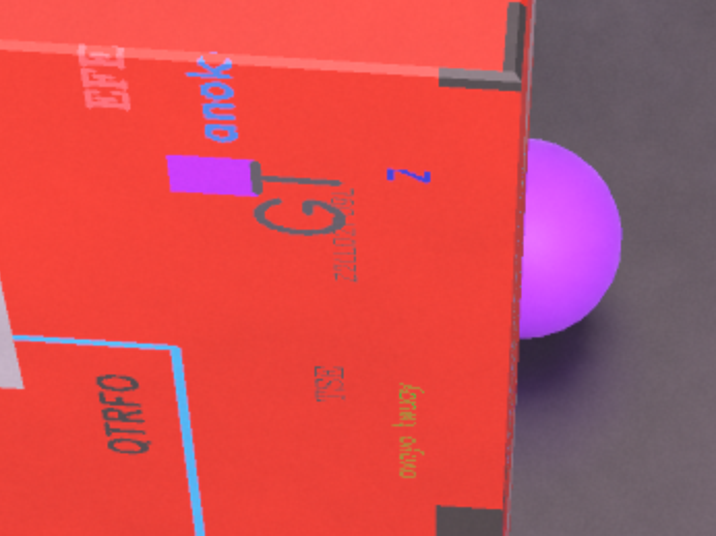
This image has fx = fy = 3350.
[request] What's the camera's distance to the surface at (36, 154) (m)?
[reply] 0.389
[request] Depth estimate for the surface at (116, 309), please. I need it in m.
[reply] 0.42
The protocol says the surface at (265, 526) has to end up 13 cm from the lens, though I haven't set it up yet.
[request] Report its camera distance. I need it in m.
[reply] 0.47
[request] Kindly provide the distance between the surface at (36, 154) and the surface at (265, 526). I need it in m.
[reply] 0.098
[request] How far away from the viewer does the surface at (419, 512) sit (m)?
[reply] 0.462
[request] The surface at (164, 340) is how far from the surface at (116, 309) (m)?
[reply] 0.009
